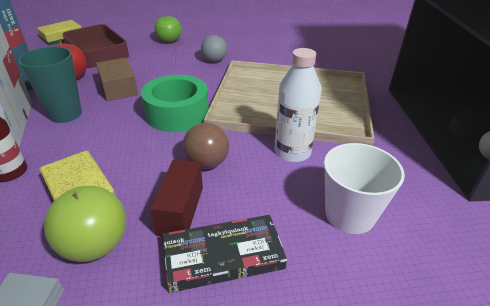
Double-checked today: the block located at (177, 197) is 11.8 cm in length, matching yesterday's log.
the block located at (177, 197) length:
11.8 cm
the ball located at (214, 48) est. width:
6.6 cm
